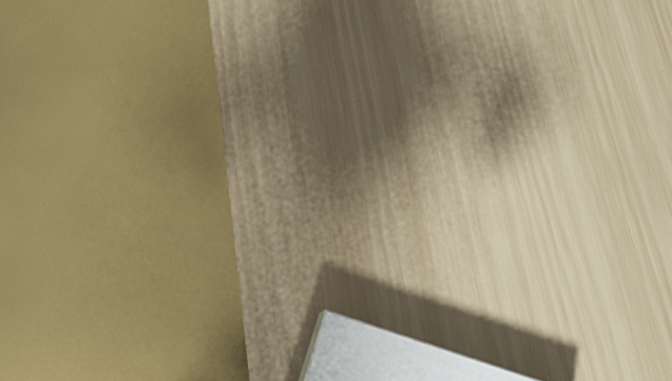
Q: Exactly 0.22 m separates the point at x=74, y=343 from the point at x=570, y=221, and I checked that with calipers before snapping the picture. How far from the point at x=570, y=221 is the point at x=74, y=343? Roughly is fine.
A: As the crow flies, the point at x=74, y=343 to the point at x=570, y=221 is 0.22 m.
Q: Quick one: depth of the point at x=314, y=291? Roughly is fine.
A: The point at x=314, y=291 has a depth from the camera of 0.26 m.
